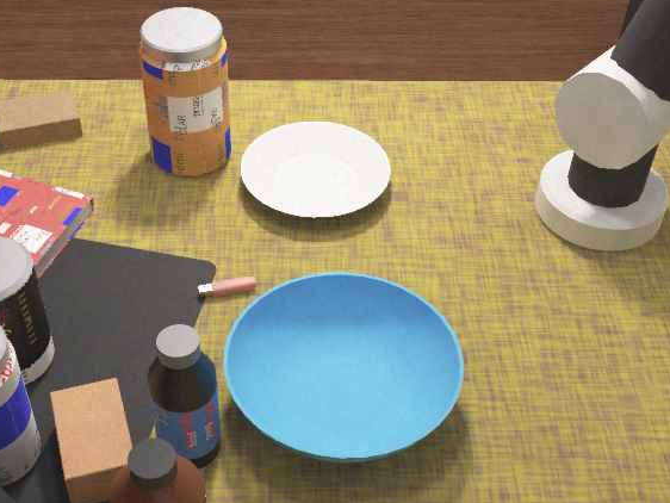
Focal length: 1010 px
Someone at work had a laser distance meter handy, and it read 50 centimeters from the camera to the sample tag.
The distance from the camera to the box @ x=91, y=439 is 73 centimeters.
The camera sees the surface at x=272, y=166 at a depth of 102 centimeters.
